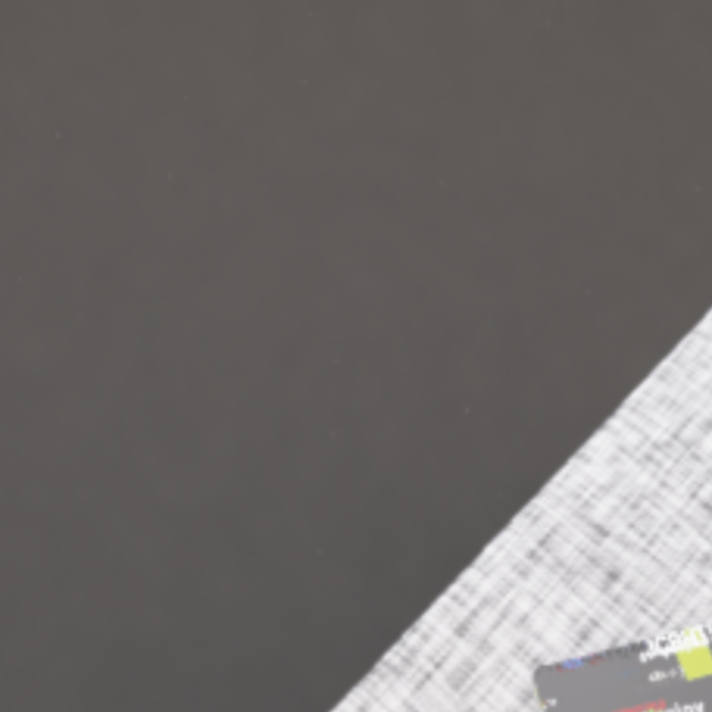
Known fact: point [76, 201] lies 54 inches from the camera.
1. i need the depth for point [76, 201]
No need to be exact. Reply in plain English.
The camera sees point [76, 201] at a depth of 54 inches.
